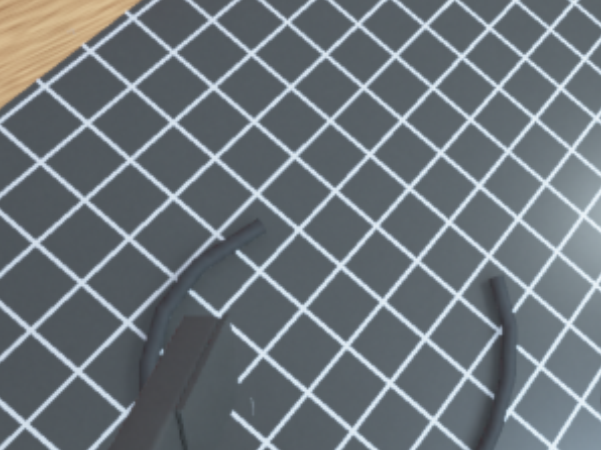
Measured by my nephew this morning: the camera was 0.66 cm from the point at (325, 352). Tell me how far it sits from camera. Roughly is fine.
It looks closer to 32 cm, so I'd double-check that 0.66 cm.
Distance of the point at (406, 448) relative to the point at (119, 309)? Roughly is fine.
Approximately 12 cm.
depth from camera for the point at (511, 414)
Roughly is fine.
Approximately 32 cm.
